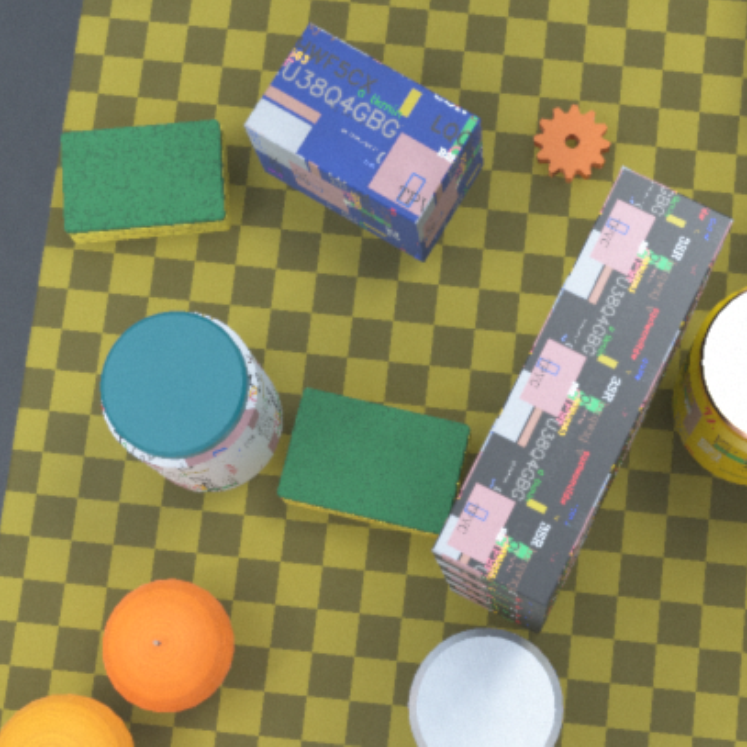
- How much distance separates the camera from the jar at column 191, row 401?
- 103.6 centimeters
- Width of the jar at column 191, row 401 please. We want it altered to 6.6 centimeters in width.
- 7.2 centimeters
